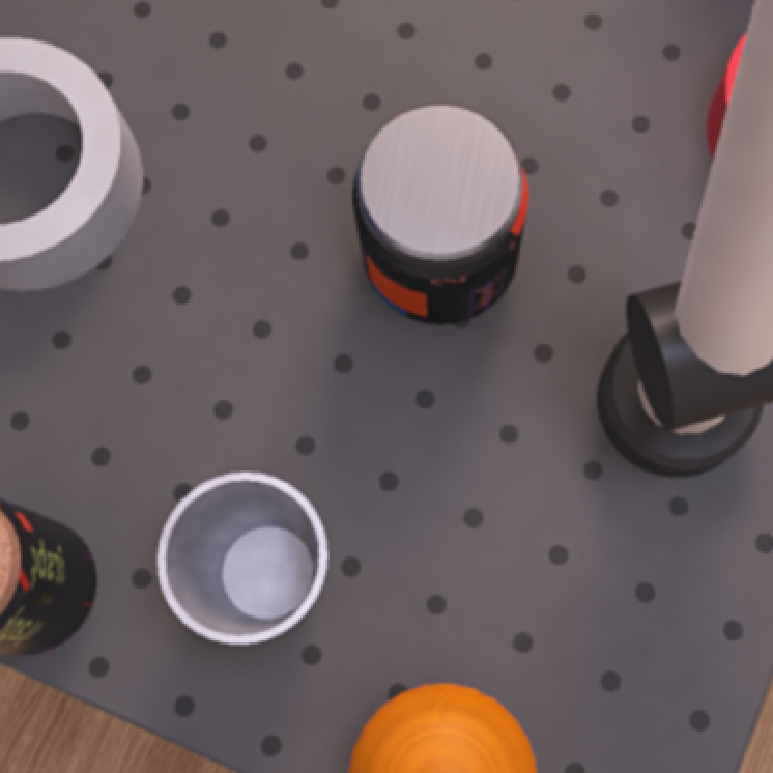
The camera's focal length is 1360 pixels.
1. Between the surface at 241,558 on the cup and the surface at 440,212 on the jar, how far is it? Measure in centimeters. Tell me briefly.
approx 18.9 cm
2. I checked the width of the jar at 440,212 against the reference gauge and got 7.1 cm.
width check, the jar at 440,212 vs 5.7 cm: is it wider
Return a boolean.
True
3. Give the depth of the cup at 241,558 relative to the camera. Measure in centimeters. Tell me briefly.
62.1 cm from the camera.
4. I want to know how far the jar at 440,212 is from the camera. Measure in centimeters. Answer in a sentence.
The depth is 56 cm.
